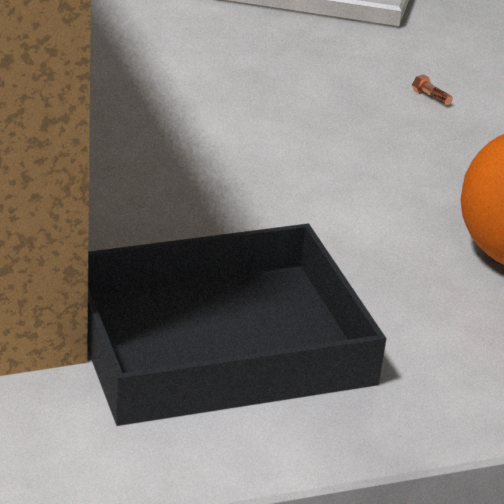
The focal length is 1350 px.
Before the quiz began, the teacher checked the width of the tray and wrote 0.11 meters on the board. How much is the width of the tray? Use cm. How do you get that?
Physical span = 11.0 cm (from the question)
There's nothing to calculate: the width is 11.0 cm.
